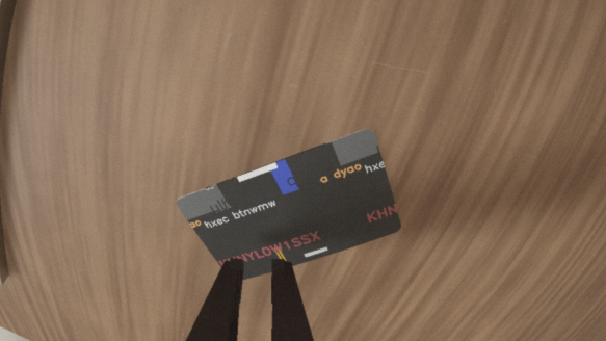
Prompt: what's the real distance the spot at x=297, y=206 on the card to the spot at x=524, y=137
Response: 10.6 centimeters

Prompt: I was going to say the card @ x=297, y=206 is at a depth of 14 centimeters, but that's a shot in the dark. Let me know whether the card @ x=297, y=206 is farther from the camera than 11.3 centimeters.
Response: yes

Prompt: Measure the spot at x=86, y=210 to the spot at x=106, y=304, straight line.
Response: 7.3 centimeters

